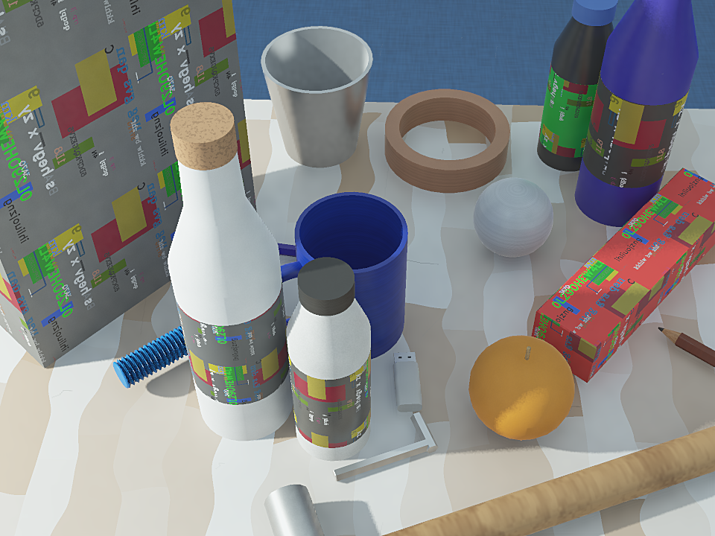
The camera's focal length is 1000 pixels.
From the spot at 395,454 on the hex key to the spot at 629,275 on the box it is 19.9 cm.
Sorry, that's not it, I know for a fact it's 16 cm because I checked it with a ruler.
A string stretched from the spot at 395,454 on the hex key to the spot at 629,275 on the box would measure 16 cm.
